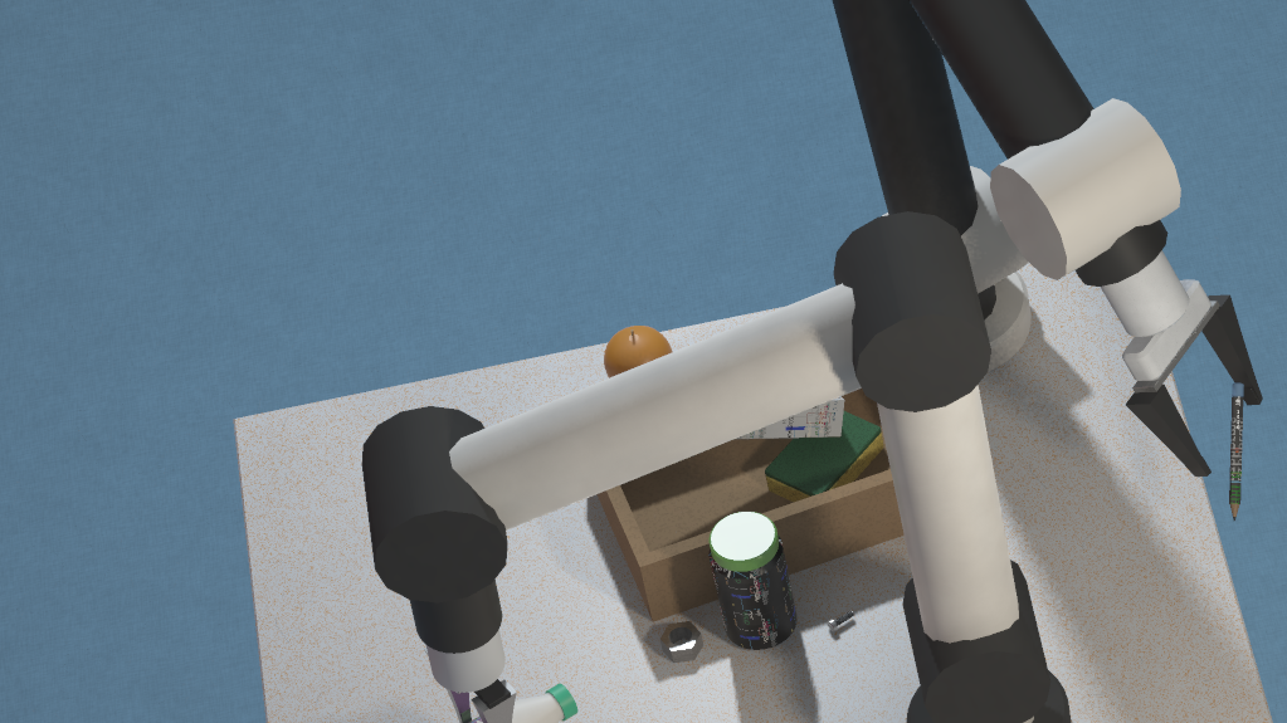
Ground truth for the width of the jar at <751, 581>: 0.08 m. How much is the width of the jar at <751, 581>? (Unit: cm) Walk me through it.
True span = 8.0 cm, as given
Answer: 8.0 cm
